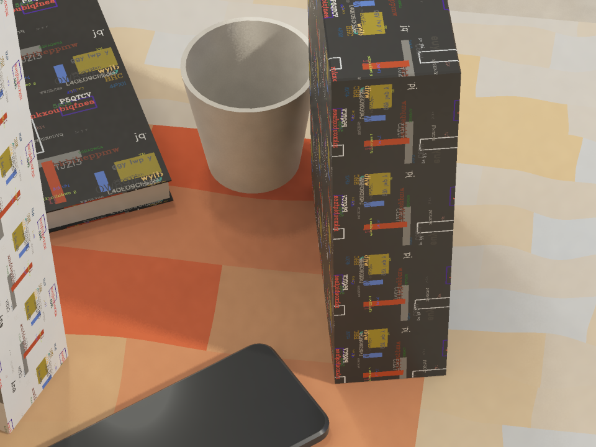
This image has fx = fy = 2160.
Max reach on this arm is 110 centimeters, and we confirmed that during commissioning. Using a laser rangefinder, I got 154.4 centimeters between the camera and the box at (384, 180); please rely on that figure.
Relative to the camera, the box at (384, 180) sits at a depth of 154.4 centimeters.
